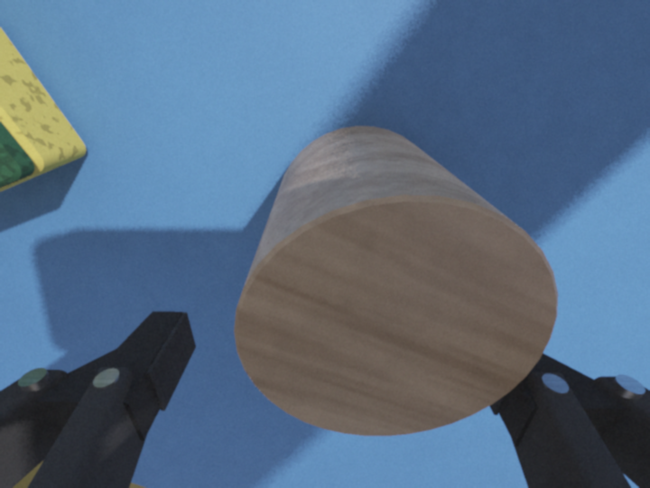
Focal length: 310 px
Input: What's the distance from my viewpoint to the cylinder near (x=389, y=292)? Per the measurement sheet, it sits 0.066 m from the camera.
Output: I'll go with the given 0.066 m.
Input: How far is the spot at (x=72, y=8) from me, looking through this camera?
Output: 0.11 m from the camera.
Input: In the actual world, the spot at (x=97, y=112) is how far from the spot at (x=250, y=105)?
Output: I get 0.062 m.
